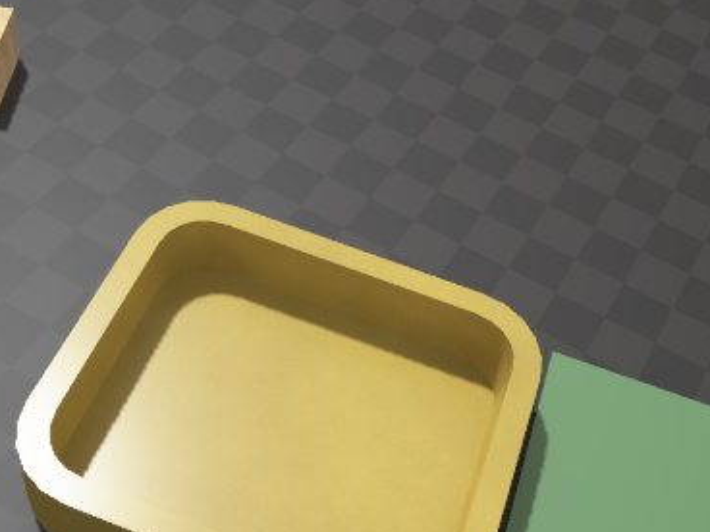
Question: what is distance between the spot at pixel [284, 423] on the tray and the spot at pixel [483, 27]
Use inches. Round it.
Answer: About 8in.

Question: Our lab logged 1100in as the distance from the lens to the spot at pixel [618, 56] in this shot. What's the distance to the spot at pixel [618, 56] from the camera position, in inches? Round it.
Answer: I think there's been a mix-up: it looks like 16in, not 1100in.

